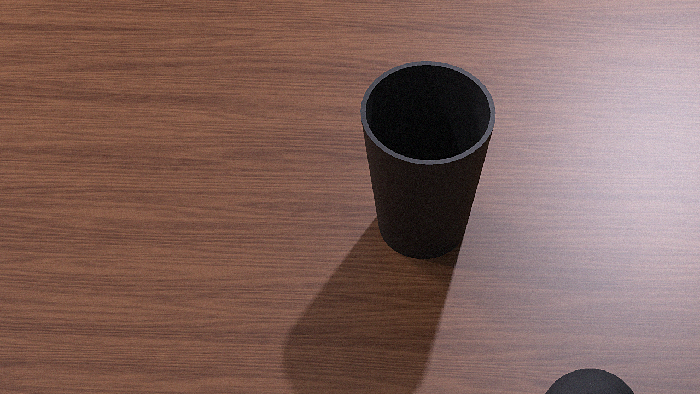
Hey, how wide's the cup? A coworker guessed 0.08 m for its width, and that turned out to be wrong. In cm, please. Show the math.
Distance from the camera ≈ 104.9 cm
Edges: (369, 168), (486, 149)
Apparent size = √((486 - 369)² + (168 - 149)²) = 119 px
Focal length ≈ 1830 px
Physical size = distance from the camera · apparent size / focal length = 104.9 · 119 / 1830 = 6.8 cm
